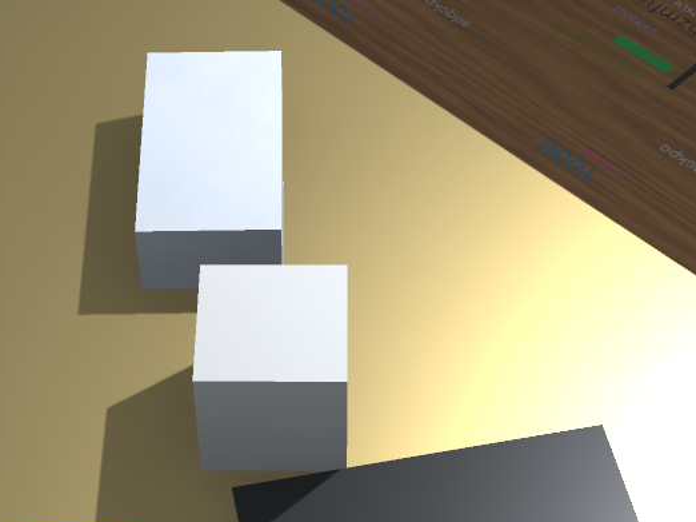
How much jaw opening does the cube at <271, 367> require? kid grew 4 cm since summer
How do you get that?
Distance ≈ 41.6 cm
Opposite edges: (194, 368), (347, 368)
Span in the image = 347 - 194 = 153 px
Focal length ≈ 1810 px
Physical span = distance · span in the image / focal length = 41.6 · 153 / 1810 = 3.5 cm
